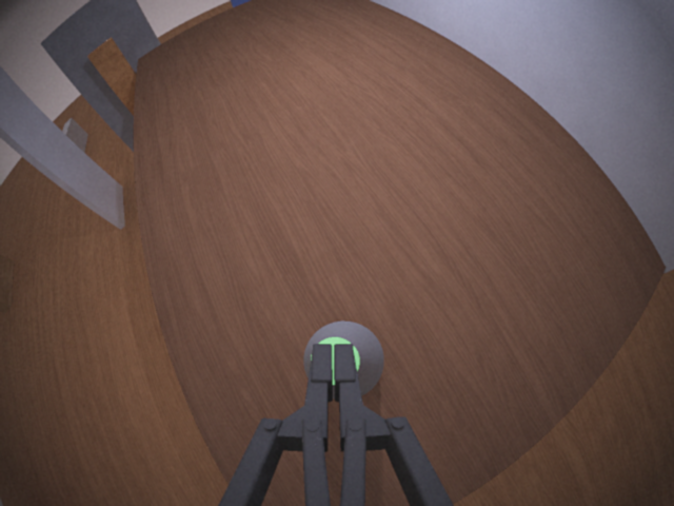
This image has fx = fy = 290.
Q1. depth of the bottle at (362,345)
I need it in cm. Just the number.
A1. 20.2

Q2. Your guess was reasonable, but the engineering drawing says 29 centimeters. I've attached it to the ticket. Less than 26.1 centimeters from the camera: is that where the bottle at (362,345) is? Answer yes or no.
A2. No.

